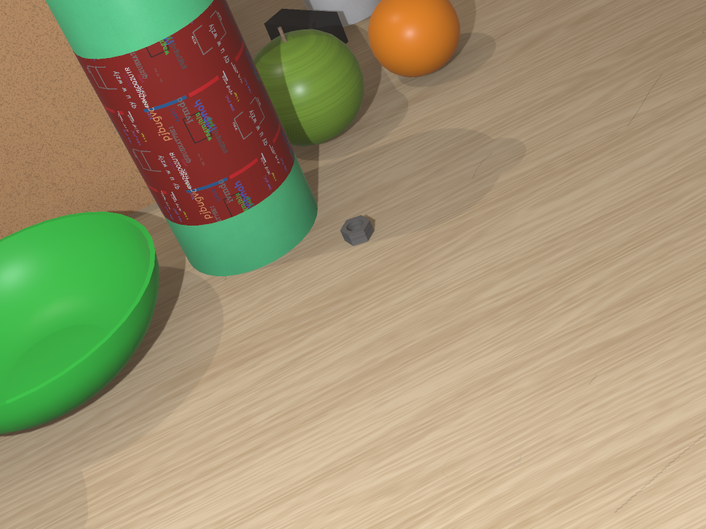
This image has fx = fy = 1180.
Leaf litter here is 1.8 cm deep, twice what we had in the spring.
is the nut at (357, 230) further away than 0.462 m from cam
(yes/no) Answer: yes
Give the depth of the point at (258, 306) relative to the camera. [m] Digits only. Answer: 0.673
